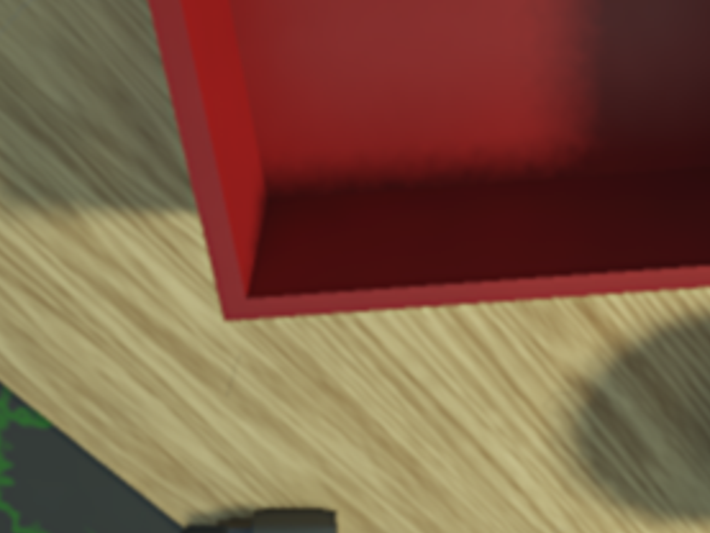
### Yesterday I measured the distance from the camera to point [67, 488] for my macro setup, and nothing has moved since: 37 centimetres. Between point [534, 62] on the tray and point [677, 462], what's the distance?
16.3 centimetres

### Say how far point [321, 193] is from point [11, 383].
12.6 centimetres

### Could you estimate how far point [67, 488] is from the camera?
37 centimetres

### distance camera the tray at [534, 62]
25.7 centimetres

